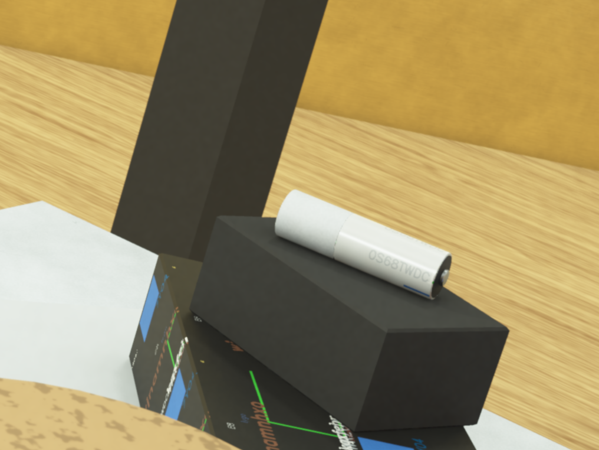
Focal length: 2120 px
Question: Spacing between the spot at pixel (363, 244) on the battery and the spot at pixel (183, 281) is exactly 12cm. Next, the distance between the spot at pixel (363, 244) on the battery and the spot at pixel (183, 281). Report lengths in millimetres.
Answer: 120 millimeters

